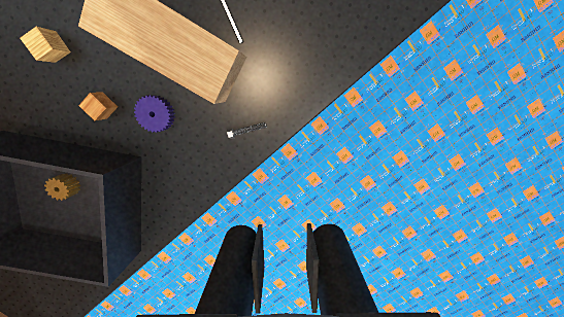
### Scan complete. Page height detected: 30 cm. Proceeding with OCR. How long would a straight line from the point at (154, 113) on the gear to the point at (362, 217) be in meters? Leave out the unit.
0.95

